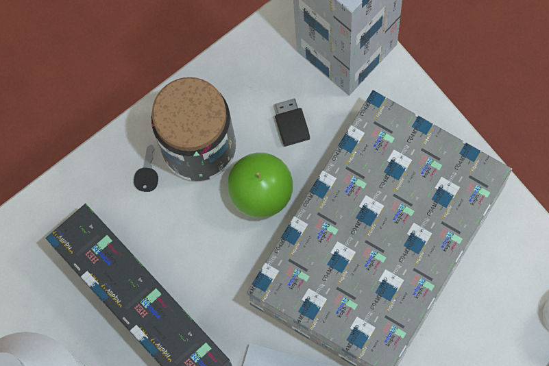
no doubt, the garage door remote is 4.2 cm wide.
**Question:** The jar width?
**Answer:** About 7 cm.

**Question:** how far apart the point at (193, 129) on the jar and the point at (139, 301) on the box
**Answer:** About 17 cm.

